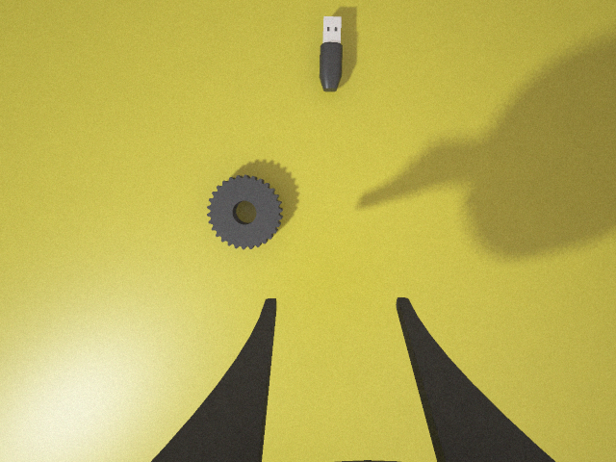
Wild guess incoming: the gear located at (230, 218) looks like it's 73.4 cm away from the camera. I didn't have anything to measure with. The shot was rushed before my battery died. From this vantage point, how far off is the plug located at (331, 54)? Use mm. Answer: 163 millimeters.
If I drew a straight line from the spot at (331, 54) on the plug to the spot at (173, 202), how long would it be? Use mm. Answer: 106 millimeters.
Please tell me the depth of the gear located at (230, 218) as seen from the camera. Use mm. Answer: 174 millimeters.
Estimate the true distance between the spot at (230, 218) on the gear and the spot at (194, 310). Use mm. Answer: 55 millimeters.
